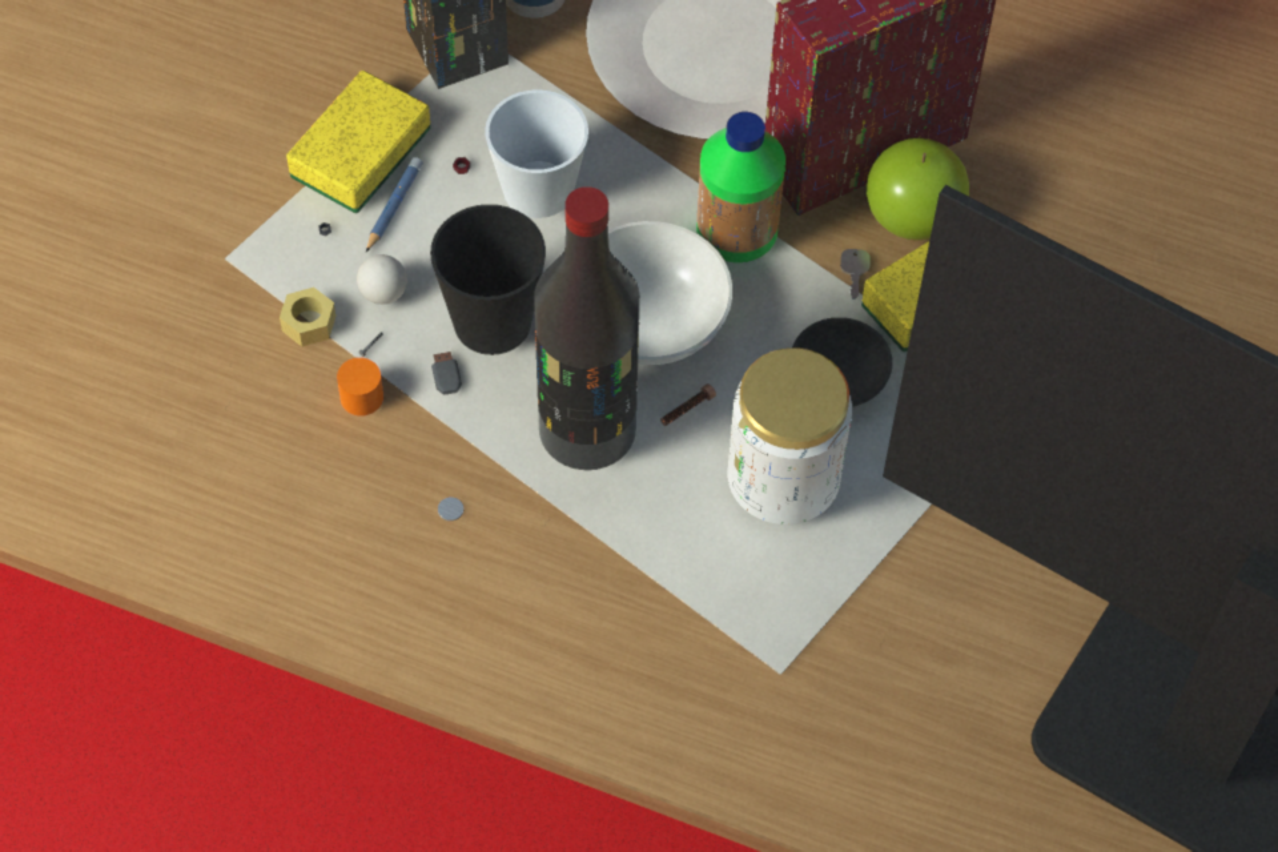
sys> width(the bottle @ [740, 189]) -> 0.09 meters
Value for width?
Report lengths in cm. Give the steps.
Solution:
Real span = 9.0 cm, as given
Answer: 9.0 cm
